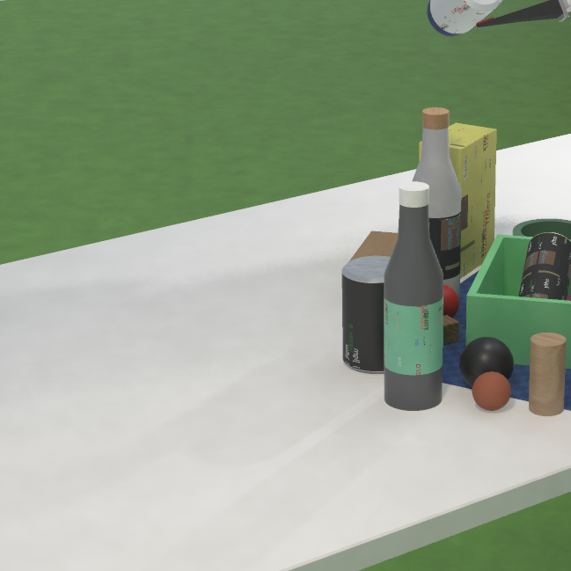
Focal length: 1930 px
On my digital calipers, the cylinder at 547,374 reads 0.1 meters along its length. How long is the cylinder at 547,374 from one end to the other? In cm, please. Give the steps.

Actual size = 10.0 cm (your figure)
There's nothing to calculate: the length is 10.0 cm.
